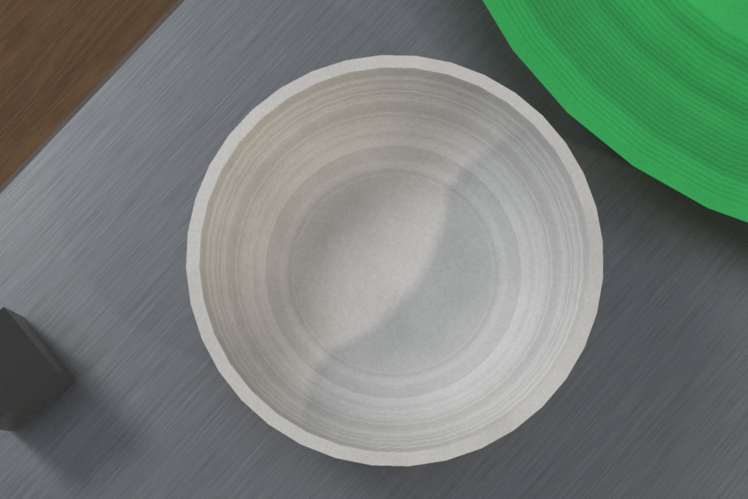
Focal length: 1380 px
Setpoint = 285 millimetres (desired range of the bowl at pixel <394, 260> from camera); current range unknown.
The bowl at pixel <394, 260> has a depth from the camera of 336 millimetres.
